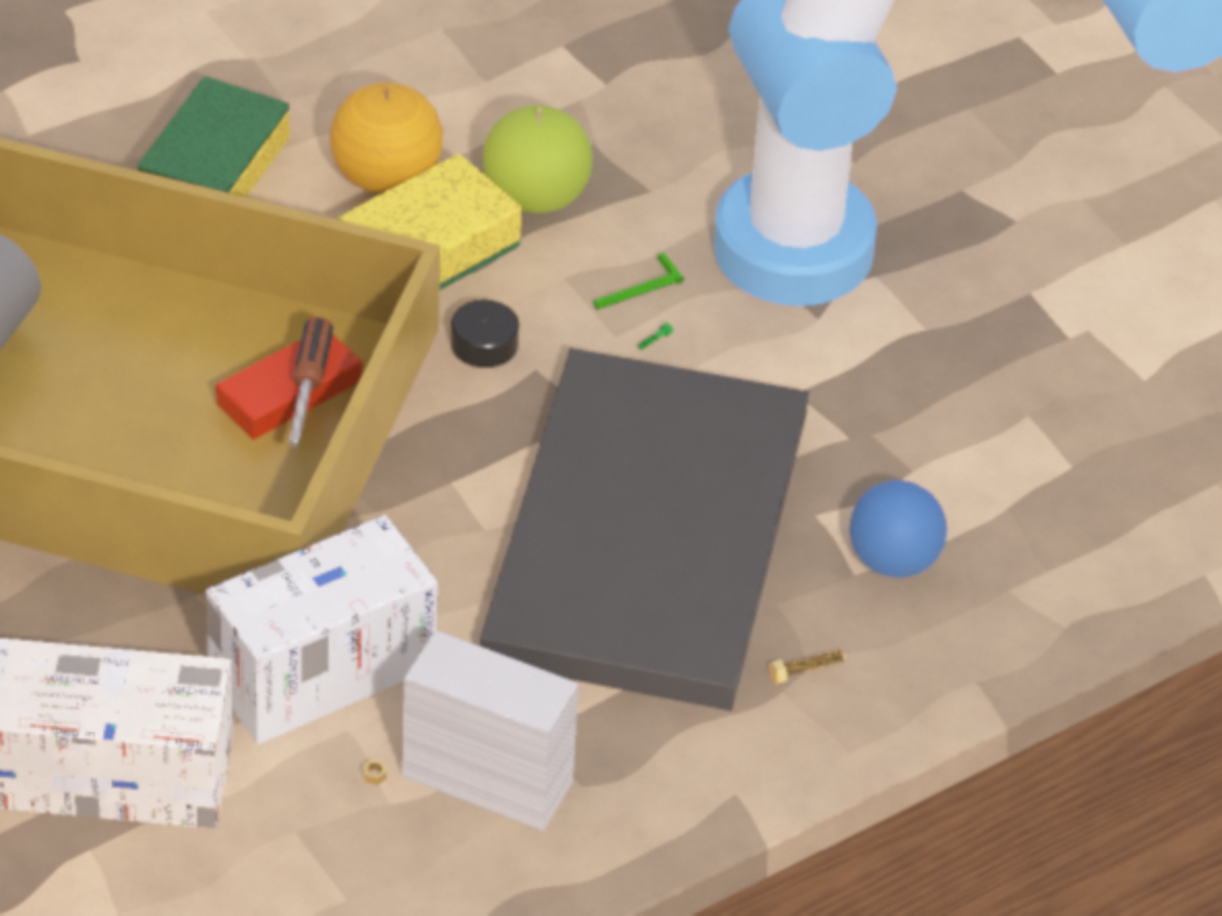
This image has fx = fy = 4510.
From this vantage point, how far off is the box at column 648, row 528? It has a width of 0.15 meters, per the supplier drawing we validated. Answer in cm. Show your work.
Actual span = 15.0 cm (from the question)
Edge pixels: (524, 494), (769, 555)
Span in the image = √((769 - 524)² + (555 - 494)²) = 252 px
Distance = focal length × actual span / span in the image = 4510 × 15.0 / 252 = 268.5 cm
